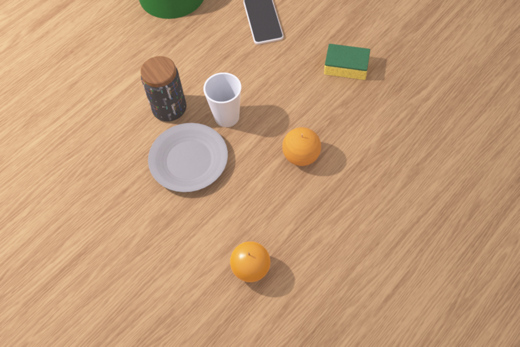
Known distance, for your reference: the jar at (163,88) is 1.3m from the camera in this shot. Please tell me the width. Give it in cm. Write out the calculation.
Depth ≈ 130.0 cm (given)
Edges: (146, 94), (181, 82)
Apparent size = √((181 - 146)² + (94 - 82)²) = 37 px
Focal length ≈ 610 px
Physical size = depth × apparent size / focal length = 130.0 × 37 / 610 = 7.9 cm
